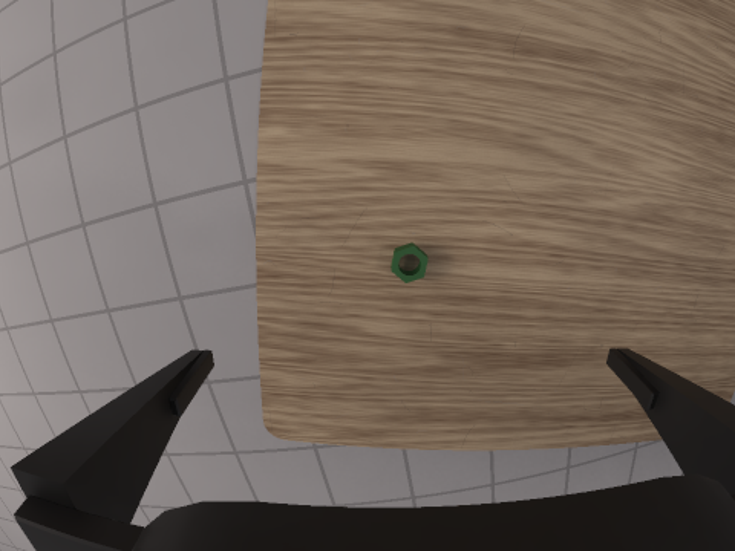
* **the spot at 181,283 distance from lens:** 22.2 cm.
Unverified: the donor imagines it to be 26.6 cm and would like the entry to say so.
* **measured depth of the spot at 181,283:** 22.2 cm.
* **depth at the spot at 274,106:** 19.4 cm.
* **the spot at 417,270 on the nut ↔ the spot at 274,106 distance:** 10.4 cm.
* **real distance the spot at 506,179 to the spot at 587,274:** 6.8 cm.
